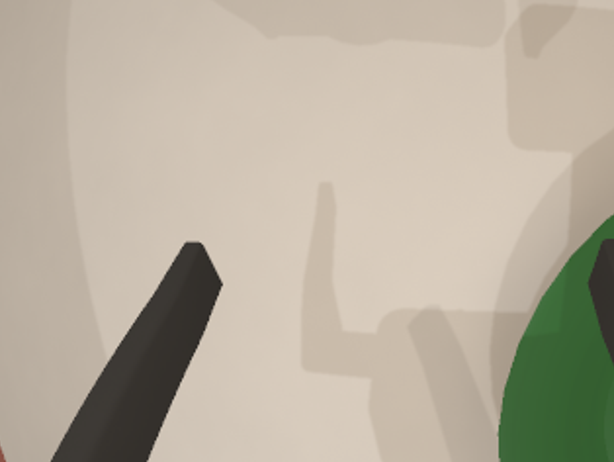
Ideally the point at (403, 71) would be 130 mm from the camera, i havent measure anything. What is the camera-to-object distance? Close to 171 mm.
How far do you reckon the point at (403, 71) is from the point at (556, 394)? Straight line: 136 mm.
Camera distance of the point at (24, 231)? Maybe 274 mm.
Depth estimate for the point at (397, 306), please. Roughly 170 mm.
